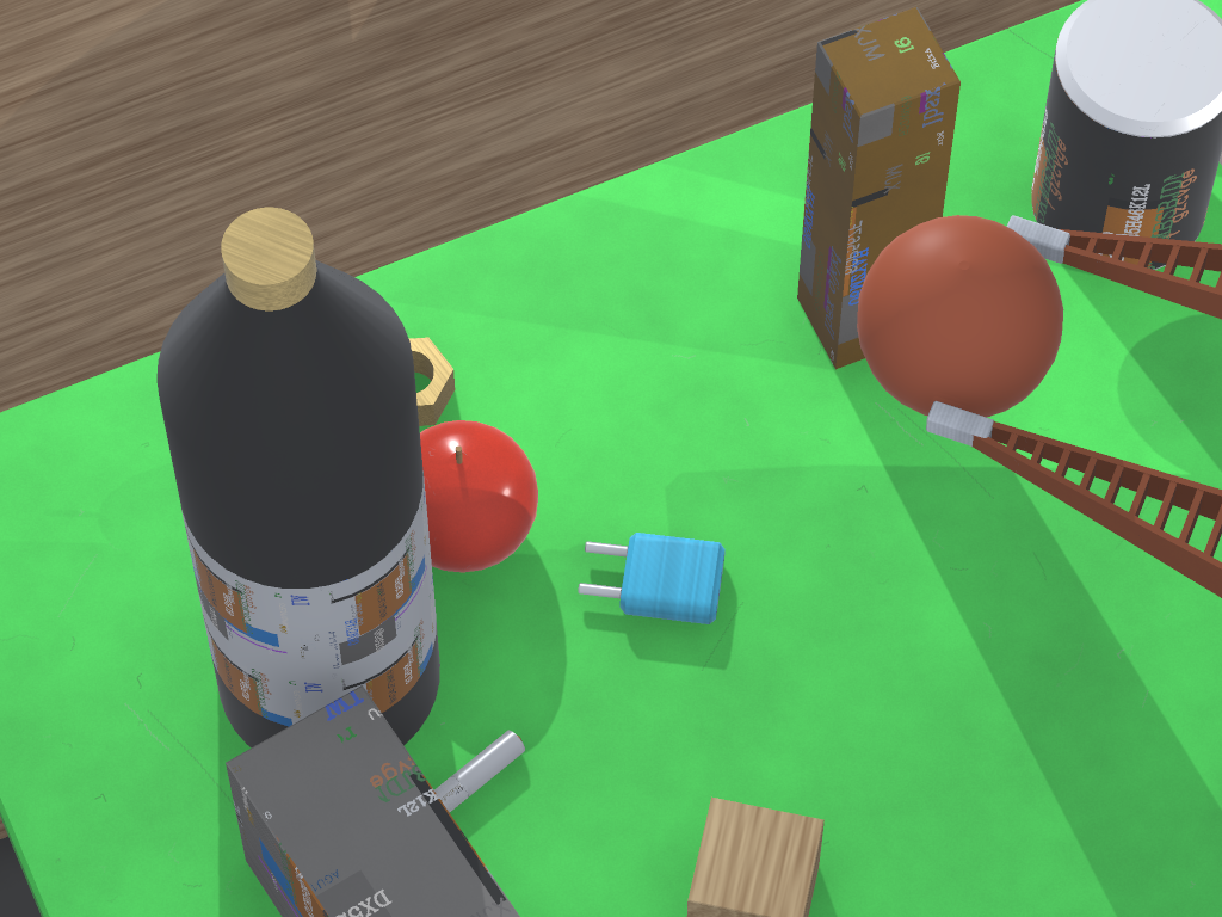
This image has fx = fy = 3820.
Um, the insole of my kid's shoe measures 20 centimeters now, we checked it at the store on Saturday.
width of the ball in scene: 7 centimeters
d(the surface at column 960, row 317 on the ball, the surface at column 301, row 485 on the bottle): 24 centimeters
